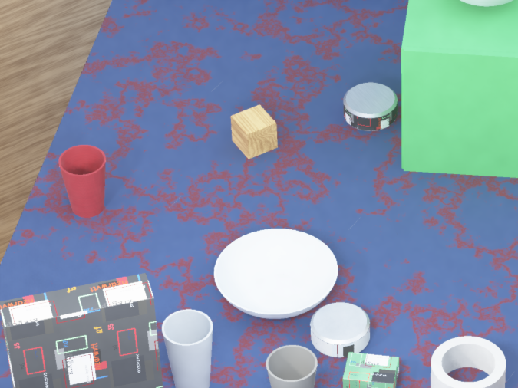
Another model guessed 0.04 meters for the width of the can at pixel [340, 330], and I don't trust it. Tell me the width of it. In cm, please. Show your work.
Distance ≈ 358.2 cm
Edge pixels: (311, 329), (369, 329)
Apparent size = 369 − 311 = 58 px
Focal length ≈ 2510 px
Physical size = distance × apparent size ÷ focal length = 358.2 × 58 ÷ 2510 = 8.3 cm
